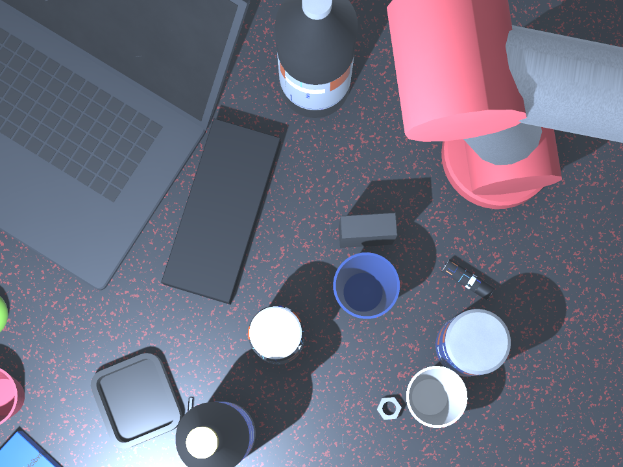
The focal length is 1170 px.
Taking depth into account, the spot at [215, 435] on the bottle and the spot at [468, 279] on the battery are 43.7 centimetres apart.
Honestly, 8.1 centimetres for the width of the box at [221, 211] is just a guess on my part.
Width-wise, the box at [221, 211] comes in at 8.7 centimetres.
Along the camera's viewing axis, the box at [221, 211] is 141.5 centimetres out.
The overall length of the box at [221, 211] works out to 21.2 centimetres.
